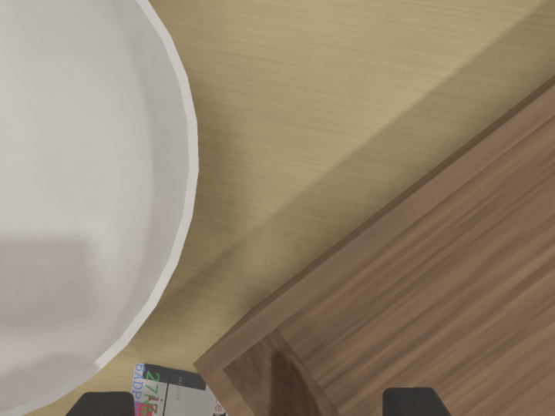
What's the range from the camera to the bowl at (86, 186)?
Along the camera's viewing axis, the bowl at (86, 186) is 18.5 cm out.
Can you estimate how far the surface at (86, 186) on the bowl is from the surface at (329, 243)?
The vector from the surface at (86, 186) on the bowl to the surface at (329, 243) has a length of 10.6 cm.
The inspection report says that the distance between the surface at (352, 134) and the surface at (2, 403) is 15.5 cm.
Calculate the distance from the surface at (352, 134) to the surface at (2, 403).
The 3D distance between the surface at (352, 134) and the surface at (2, 403) comes to 15.5 cm.
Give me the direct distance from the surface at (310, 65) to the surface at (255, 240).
The distance from the surface at (310, 65) to the surface at (255, 240) is 7.7 cm.
